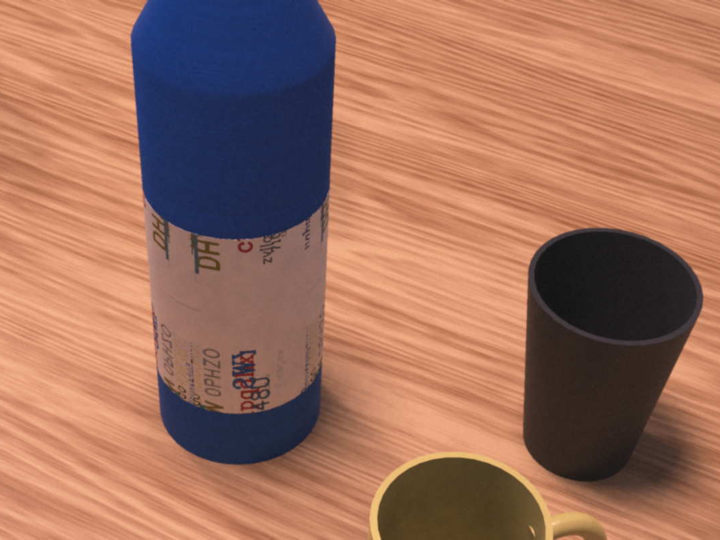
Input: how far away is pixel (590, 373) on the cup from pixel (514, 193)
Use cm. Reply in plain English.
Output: I get 27 centimetres.
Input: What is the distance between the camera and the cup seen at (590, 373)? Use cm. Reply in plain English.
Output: Somewhere near 61 centimetres.
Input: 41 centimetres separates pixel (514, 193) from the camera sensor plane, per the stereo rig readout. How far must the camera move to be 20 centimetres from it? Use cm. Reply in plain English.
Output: That would be 21 centimetres.
